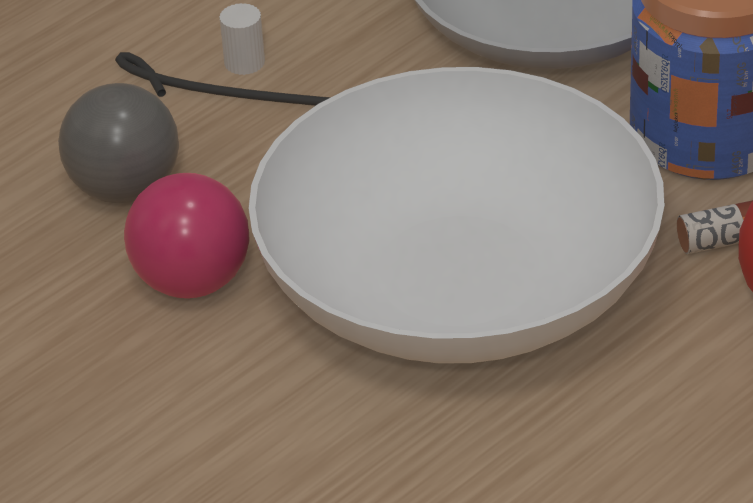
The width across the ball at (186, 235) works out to 5.6 centimetres.
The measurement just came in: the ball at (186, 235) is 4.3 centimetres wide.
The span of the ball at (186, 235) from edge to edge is 4.3 centimetres.
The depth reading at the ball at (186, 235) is 92.5 centimetres.
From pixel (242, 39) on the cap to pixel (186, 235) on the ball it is 13.7 centimetres.
